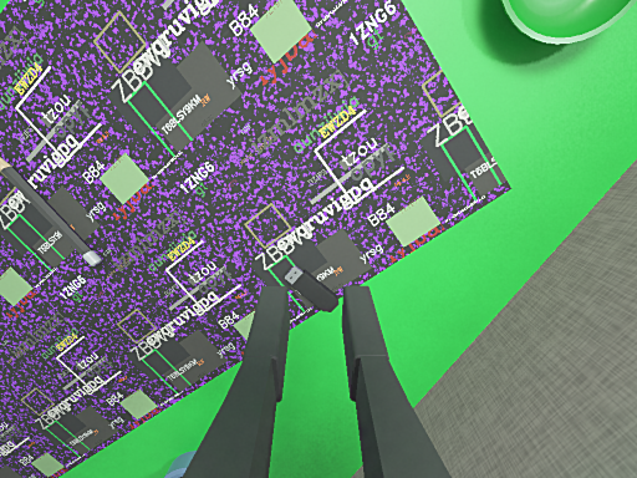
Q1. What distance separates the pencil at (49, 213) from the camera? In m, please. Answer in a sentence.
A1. Relative to the camera, the pencil at (49, 213) sits at a depth of 0.227m.

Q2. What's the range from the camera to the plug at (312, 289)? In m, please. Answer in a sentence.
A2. The distance between the lens and the plug at (312, 289) is 0.229m.

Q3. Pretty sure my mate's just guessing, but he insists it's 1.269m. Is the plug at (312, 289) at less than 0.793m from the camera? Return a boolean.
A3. true

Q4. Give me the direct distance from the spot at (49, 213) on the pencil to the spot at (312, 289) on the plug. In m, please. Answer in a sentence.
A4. Measured in 3D, the distance from the spot at (49, 213) on the pencil to the spot at (312, 289) on the plug is 0.227m.

